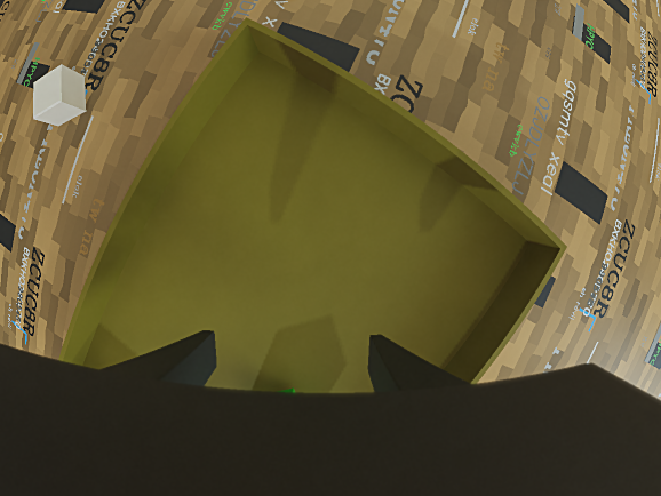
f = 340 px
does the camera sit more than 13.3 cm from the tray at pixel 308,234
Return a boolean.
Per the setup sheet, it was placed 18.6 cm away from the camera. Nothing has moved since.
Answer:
true
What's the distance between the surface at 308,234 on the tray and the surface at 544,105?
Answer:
18.1 cm
